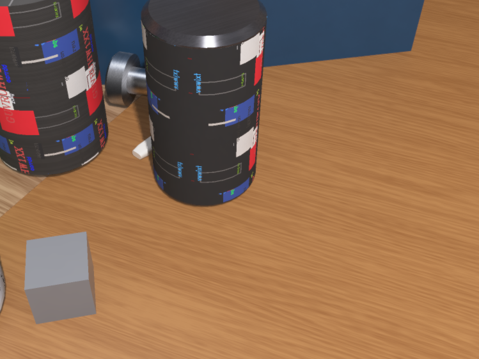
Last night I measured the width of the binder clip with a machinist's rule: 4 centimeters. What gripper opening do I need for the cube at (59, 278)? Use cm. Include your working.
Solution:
Distance from the camera ≈ 29.9 cm
Edges: (25, 283), (93, 273)
Size in the image = sqrt((93 - 25)^2 + (283 - 273)^2) = 69 px
Focal length ≈ 600 px
Physical size = distance from the camera * size in the image / focal length = 29.9 * 69 / 600 = 3.4 cm
